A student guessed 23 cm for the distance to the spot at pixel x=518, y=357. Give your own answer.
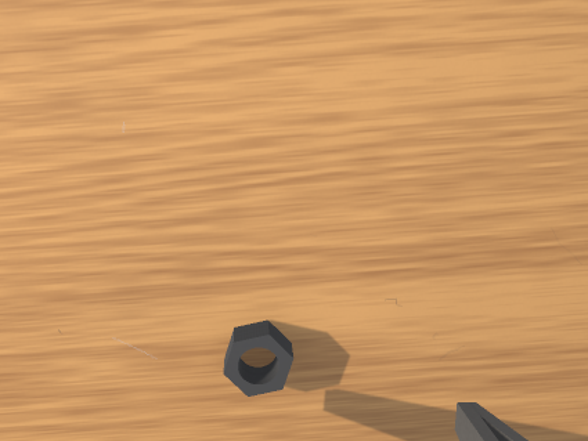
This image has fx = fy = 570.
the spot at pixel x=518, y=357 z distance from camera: 16.3 cm.
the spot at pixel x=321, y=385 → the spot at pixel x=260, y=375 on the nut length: 1.8 cm.
